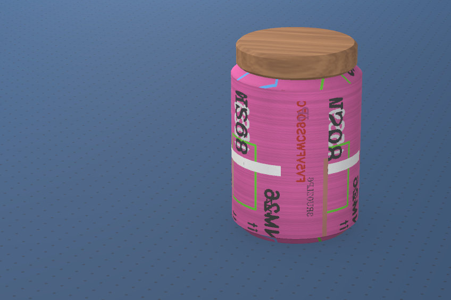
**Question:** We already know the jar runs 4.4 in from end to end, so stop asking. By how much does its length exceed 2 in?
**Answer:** 2.4 in

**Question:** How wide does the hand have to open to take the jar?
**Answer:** About 2.5 in

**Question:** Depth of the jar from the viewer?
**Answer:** About 23.7 in

